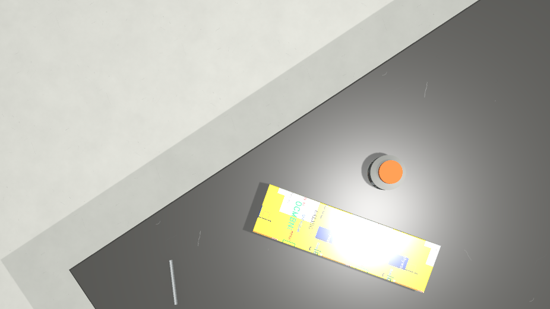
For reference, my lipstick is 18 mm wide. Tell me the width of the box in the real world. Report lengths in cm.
~6.6 cm
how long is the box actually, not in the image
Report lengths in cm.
~23.8 cm
